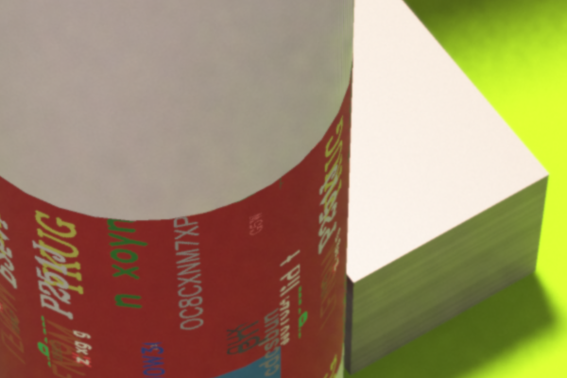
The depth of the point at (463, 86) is 72.5 centimetres.
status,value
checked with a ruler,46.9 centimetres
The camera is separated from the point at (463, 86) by 46.9 centimetres.
